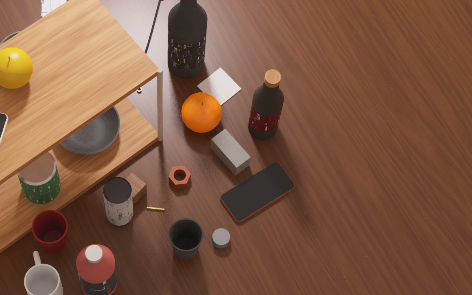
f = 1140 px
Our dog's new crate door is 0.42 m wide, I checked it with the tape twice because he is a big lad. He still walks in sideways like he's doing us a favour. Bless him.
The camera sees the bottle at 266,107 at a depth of 2.18 m.
